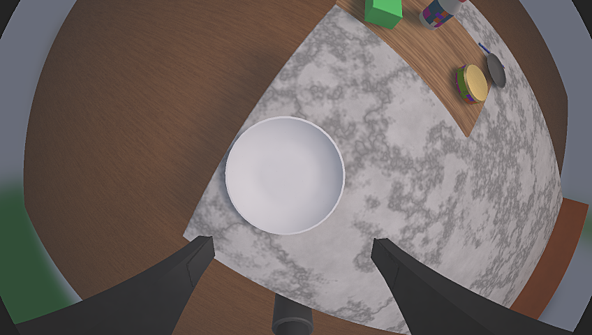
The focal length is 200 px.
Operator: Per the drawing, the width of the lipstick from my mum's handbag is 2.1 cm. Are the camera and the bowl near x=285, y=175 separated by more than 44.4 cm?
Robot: nope
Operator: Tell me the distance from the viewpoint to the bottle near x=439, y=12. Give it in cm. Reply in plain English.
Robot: Somewhere near 22.3 cm.
